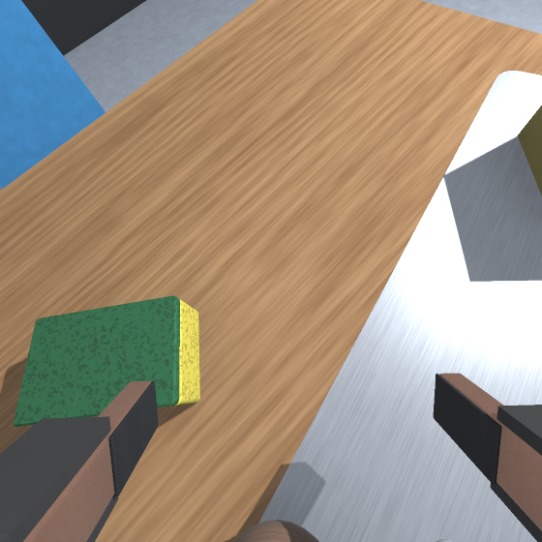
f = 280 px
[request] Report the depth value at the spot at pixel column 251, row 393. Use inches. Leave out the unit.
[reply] 6.7
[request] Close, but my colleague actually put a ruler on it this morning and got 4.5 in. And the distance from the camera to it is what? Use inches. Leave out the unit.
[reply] 4.5
